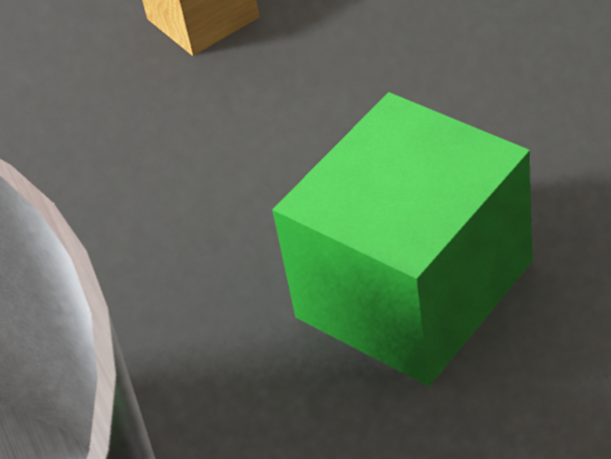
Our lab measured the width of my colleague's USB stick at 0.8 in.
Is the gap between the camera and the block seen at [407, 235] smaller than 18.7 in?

Yes.

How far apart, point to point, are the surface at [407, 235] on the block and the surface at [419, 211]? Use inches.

About 0.3 in.

